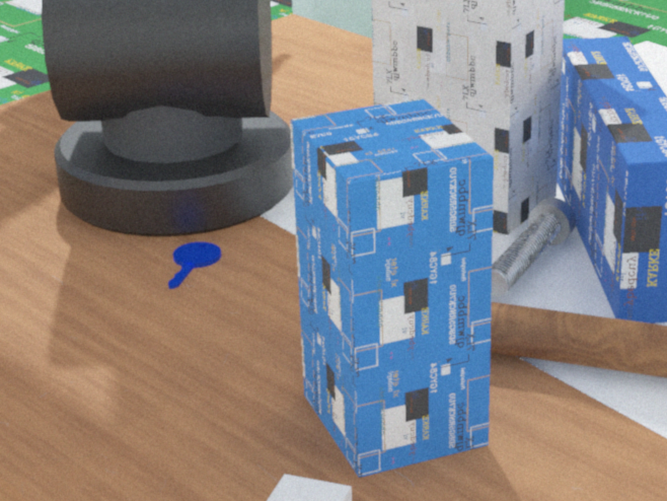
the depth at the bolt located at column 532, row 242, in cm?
79.7 centimetres
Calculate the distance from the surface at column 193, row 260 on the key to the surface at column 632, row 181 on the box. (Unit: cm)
25.2 centimetres
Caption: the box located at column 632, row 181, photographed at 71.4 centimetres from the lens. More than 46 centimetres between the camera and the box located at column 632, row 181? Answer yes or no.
yes
